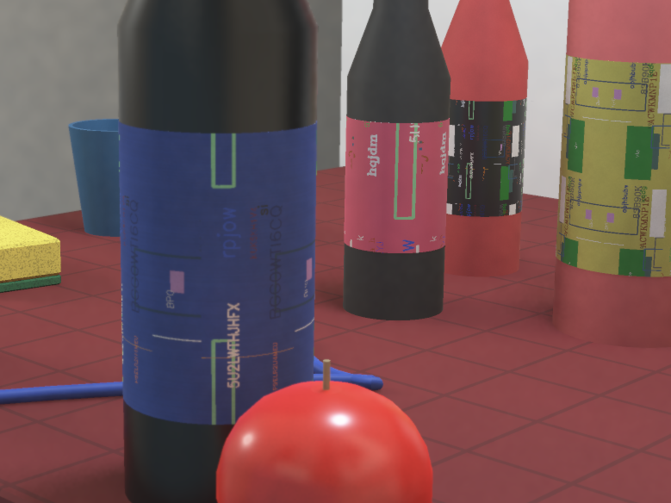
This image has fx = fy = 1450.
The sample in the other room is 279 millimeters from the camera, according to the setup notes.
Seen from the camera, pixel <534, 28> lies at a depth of 1220 millimeters.
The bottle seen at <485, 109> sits 928 millimeters from the camera.
